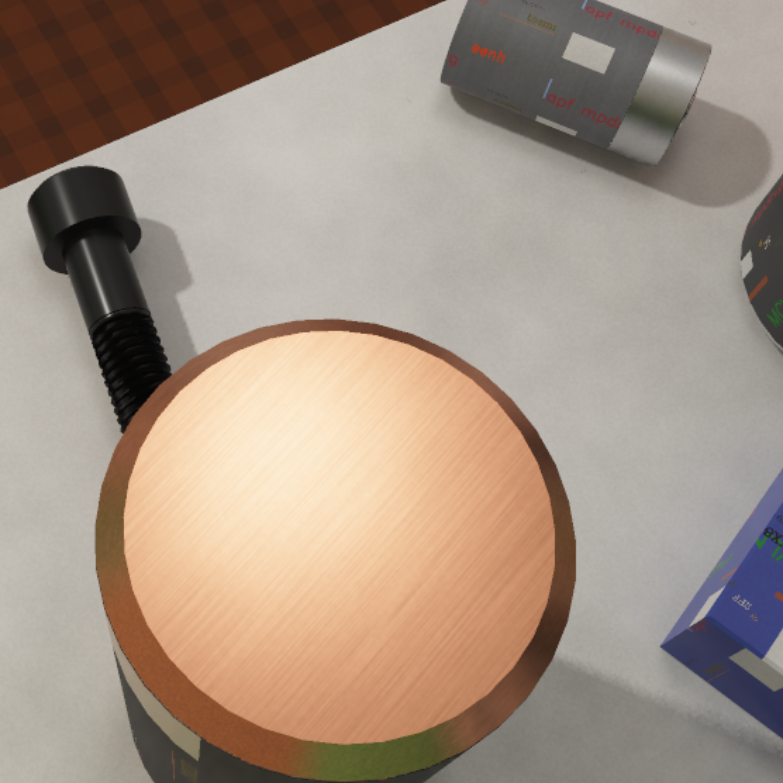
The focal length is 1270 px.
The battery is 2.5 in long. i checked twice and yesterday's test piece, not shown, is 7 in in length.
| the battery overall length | 2.5 in |
